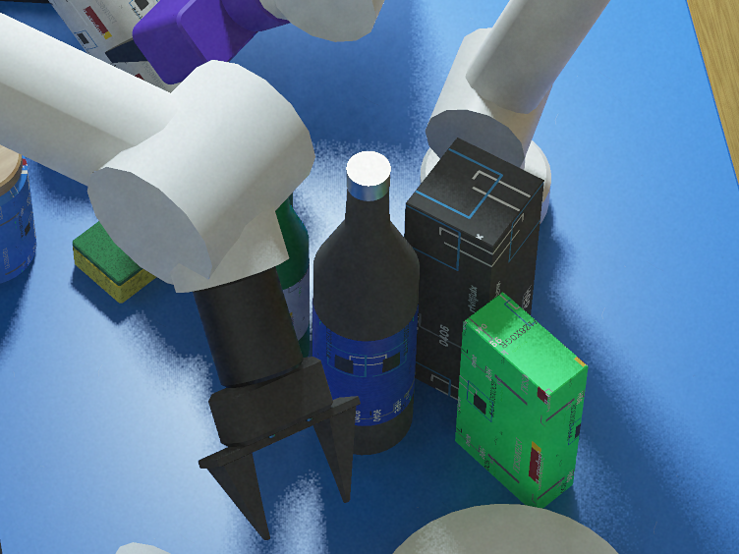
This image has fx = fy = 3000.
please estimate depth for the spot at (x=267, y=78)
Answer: ~2.47 m
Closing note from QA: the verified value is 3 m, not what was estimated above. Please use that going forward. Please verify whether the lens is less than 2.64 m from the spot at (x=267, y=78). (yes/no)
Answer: no
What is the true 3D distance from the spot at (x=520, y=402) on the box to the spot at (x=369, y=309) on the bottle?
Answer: ~0.16 m
